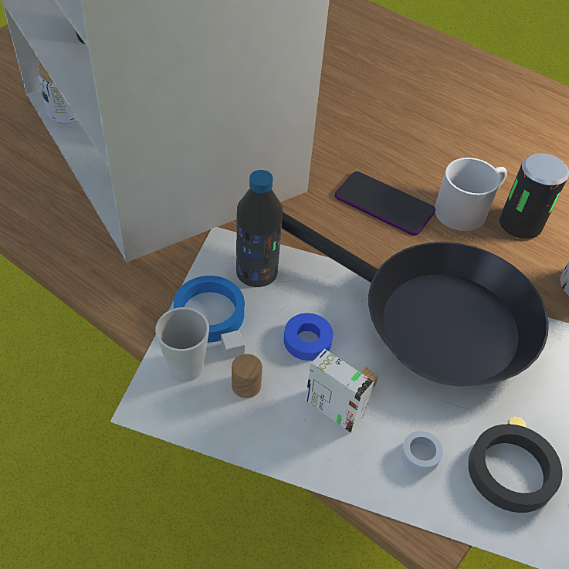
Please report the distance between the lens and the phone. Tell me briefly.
1182mm or so.
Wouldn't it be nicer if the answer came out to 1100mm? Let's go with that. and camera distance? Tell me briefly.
1182mm or so.
